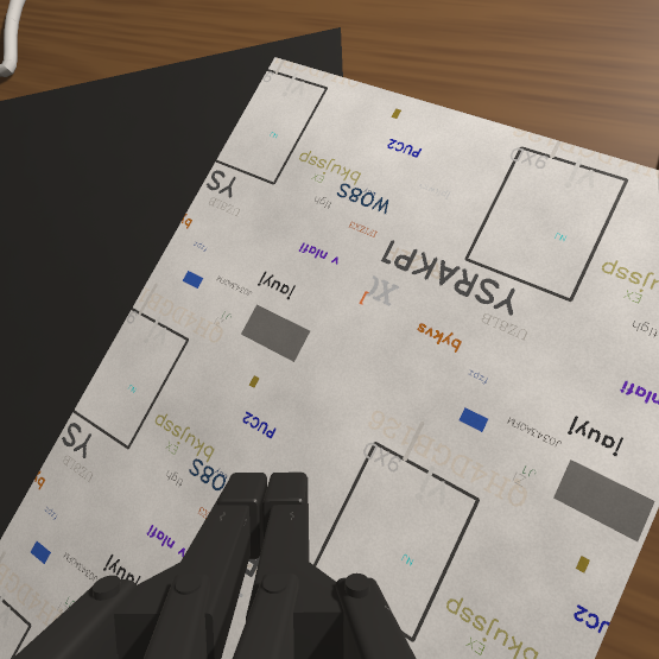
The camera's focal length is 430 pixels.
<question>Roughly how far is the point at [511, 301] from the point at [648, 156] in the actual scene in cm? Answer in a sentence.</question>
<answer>The 3D distance between the point at [511, 301] and the point at [648, 156] comes to 7.5 cm.</answer>
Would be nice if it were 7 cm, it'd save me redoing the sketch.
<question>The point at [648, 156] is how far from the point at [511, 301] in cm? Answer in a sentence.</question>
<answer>The direct distance between the point at [511, 301] and the point at [648, 156] works out to 7.5 cm.</answer>
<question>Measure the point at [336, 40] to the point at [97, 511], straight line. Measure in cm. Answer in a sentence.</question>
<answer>Measured in 3D, the distance from the point at [336, 40] to the point at [97, 511] is 23.2 cm.</answer>
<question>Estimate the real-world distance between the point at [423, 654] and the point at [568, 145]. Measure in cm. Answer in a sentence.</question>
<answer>The distance from the point at [423, 654] to the point at [568, 145] is 19.1 cm.</answer>
